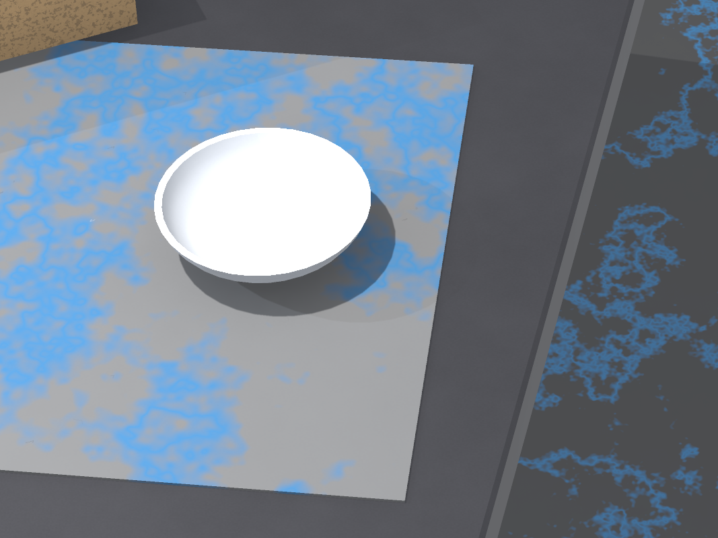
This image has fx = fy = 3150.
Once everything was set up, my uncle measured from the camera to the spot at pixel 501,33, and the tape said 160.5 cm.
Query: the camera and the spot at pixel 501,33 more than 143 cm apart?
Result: Yes
